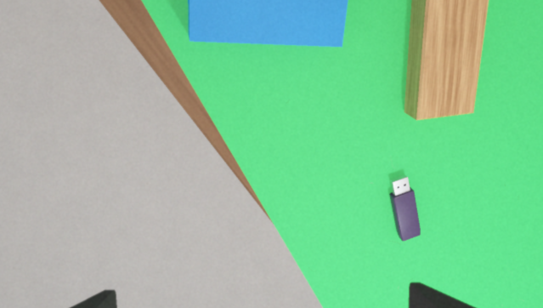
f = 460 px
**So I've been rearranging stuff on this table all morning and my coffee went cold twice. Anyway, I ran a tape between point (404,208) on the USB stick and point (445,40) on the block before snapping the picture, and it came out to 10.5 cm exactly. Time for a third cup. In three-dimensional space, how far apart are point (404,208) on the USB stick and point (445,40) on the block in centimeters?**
10.5 centimeters

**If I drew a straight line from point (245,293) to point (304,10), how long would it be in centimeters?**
83.8 centimeters

